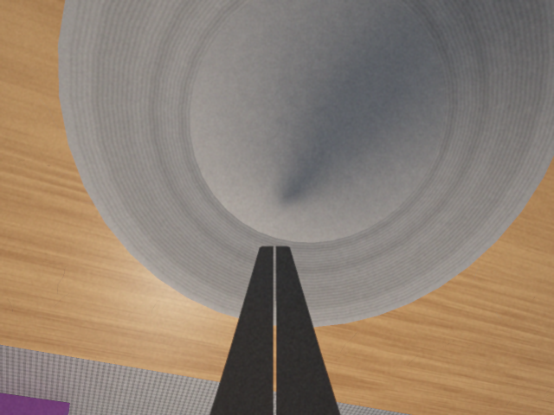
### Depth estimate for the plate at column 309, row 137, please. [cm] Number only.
12.7

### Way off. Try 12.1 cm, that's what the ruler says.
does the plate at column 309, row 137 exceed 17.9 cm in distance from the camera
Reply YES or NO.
NO

